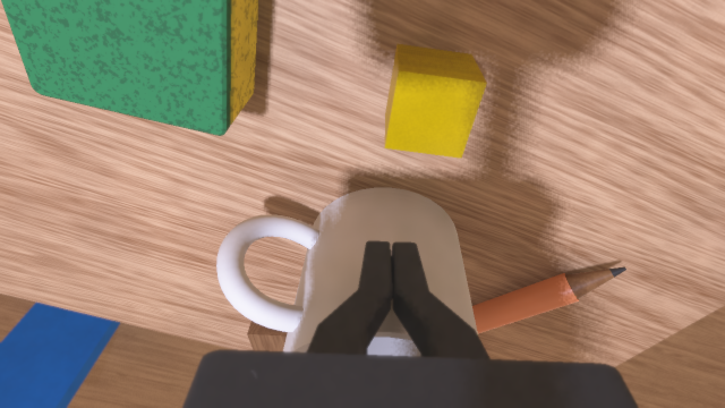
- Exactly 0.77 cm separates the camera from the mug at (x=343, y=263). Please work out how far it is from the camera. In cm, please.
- Roughly 14.3 cm. The 0.77 cm figure must have the wrong number or unit.
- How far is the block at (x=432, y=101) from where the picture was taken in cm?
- 11.8 cm
